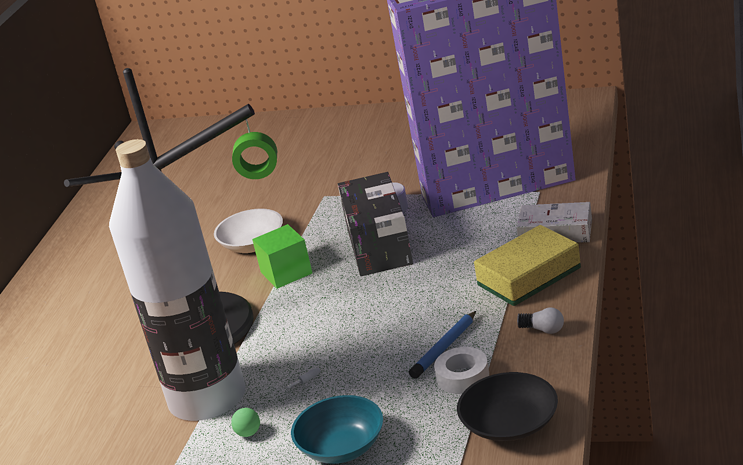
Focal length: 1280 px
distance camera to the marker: 1.39 m
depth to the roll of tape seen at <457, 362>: 1.37 m
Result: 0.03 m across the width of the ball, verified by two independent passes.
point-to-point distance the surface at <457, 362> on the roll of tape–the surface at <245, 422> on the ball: 0.24 m
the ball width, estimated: 0.03 m
